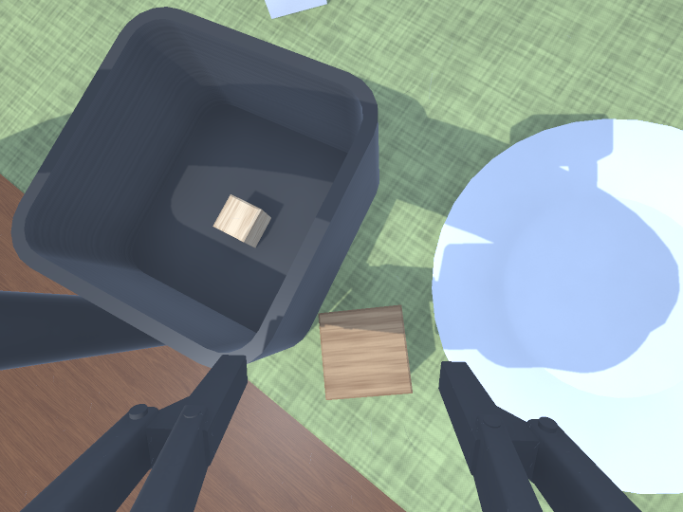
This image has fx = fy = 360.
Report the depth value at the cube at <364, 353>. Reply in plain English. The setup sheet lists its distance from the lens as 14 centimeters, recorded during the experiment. It's 14 centimeters.
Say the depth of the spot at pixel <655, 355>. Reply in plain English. Depth: 15.6 centimeters.
